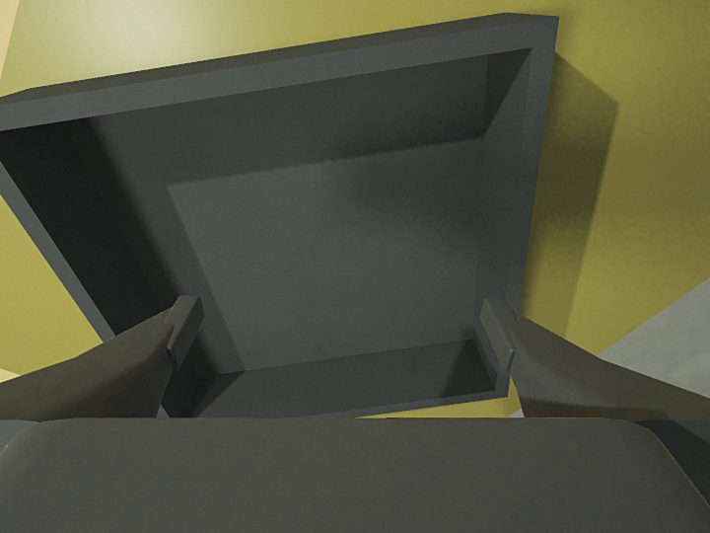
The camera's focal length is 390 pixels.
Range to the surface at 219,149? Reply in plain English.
The distance between the lens and the surface at 219,149 is 17.4 centimetres.
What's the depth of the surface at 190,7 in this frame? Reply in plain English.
Measured from the camera, the surface at 190,7 is 14.7 centimetres away.
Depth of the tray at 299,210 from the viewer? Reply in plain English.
Measured from the camera, the tray at 299,210 is 19.3 centimetres away.
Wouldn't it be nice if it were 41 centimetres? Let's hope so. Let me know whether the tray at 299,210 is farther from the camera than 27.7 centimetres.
No.
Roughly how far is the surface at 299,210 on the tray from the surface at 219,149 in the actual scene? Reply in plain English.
A string stretched from the surface at 299,210 on the tray to the surface at 219,149 would measure 4.5 centimetres.
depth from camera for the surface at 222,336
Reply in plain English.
Relative to the camera, the surface at 222,336 sits at a depth of 23.6 centimetres.
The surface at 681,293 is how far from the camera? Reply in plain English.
The surface at 681,293 is at a depth of 24.3 centimetres.
